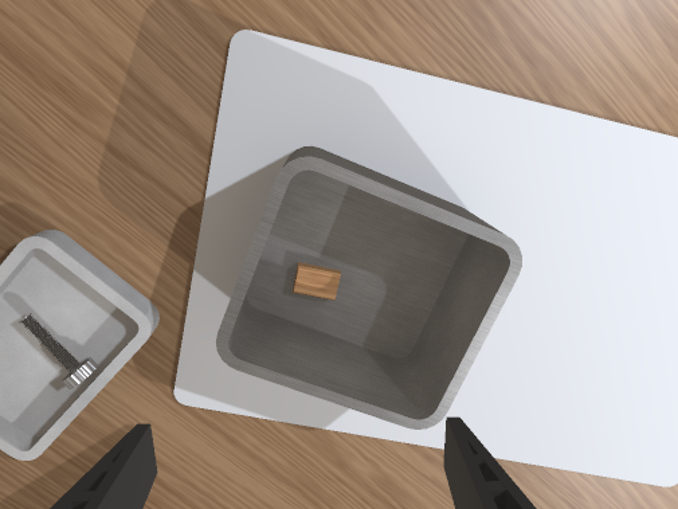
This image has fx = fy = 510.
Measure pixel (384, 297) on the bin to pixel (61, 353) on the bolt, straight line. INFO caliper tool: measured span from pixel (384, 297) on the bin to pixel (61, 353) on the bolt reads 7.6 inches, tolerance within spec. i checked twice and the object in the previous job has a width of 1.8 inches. 7.6 inches
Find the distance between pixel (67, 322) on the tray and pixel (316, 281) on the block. 6 inches
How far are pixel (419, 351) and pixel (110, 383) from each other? 7.6 inches
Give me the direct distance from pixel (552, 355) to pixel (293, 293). 6.7 inches
